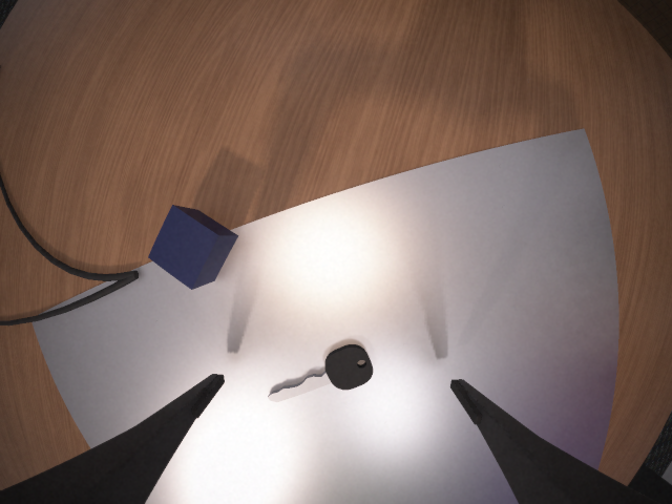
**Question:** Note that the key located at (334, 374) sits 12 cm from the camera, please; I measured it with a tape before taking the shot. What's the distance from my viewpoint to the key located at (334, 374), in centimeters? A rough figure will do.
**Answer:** 12

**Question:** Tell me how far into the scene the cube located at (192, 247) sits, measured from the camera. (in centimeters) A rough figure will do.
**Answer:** 10

